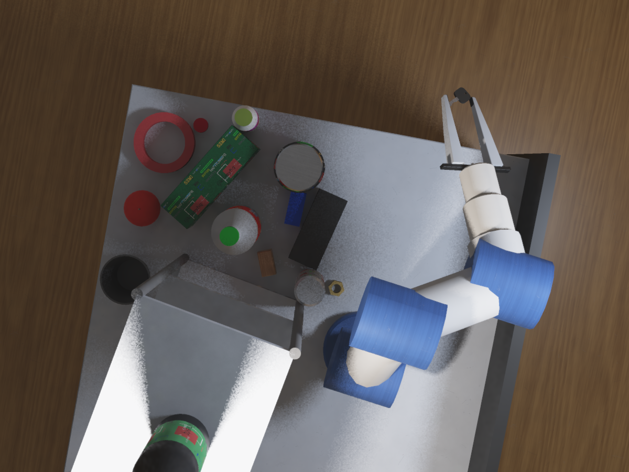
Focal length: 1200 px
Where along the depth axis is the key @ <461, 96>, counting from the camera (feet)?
approx. 6.2 ft
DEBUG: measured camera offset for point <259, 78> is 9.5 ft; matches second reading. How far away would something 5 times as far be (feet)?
47.5 ft
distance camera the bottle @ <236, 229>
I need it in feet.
approx. 6.1 ft
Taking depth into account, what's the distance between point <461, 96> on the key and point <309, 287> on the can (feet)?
approx. 1.4 ft
